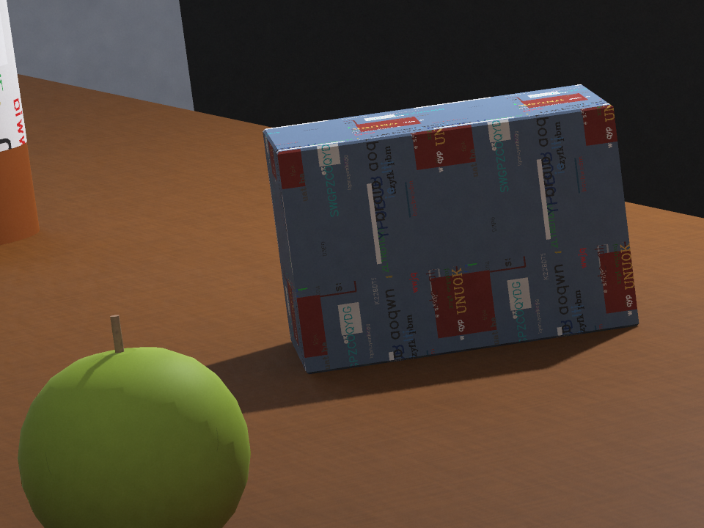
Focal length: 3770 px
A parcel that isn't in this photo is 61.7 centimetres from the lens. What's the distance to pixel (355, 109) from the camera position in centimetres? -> 240.6 centimetres
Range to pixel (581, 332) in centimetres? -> 127.9 centimetres
